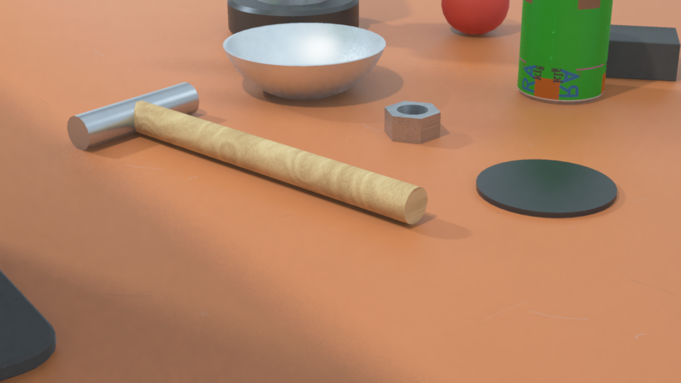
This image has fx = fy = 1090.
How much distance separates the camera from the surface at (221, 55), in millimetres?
1059 mm.

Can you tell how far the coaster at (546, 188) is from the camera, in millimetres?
742 mm.

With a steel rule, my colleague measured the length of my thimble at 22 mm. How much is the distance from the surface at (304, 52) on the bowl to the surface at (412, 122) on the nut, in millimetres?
211 mm.

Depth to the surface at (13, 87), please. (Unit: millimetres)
967 mm.

